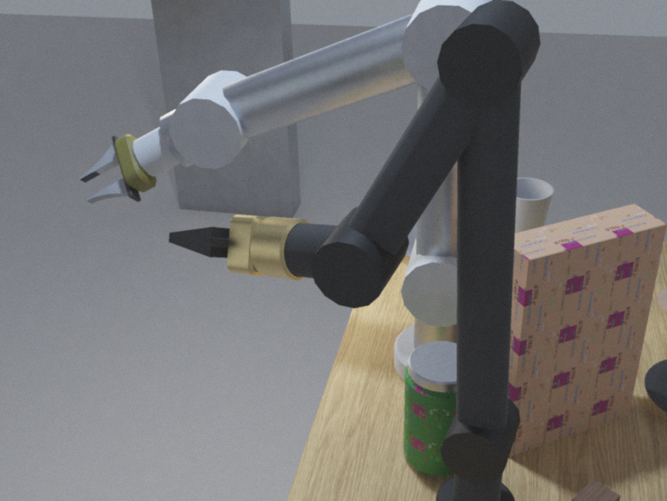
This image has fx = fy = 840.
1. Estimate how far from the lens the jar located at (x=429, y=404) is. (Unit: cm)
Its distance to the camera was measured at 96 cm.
96 centimetres
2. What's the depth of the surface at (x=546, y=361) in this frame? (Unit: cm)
98.5 centimetres
